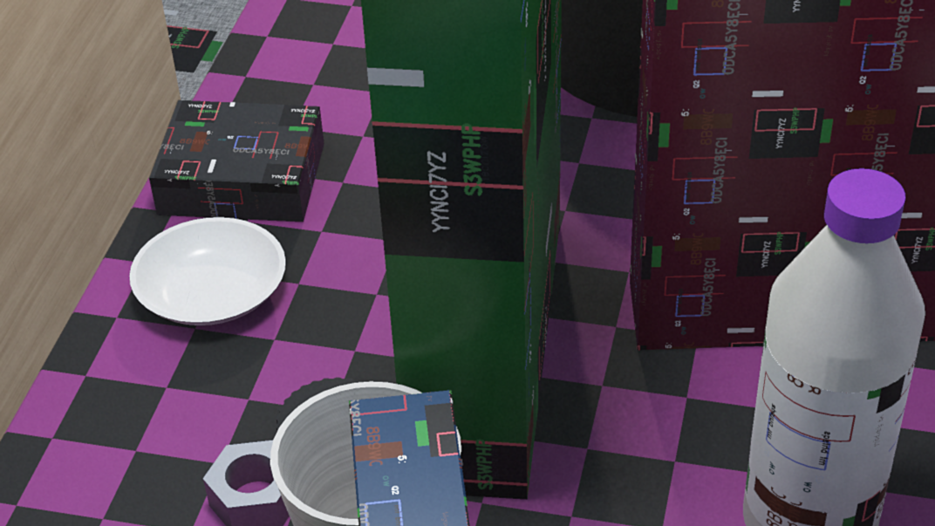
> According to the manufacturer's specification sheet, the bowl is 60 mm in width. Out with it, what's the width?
60 mm
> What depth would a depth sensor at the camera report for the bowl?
roughly 679 mm
